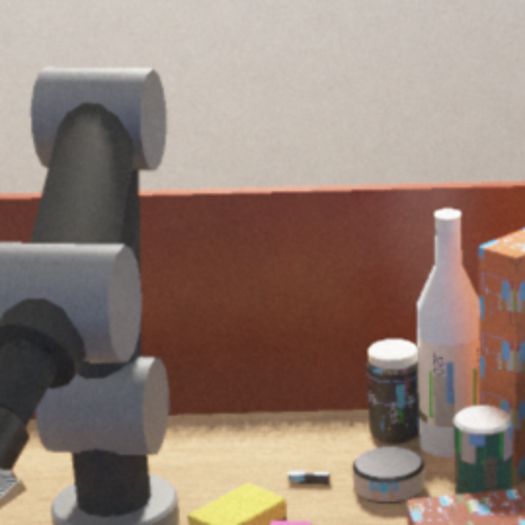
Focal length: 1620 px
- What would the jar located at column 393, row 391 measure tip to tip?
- 0.13m
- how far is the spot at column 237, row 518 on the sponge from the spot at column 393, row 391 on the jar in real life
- 0.29m
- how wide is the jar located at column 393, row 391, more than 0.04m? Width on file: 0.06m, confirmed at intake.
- yes
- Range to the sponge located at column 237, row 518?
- 1.8m
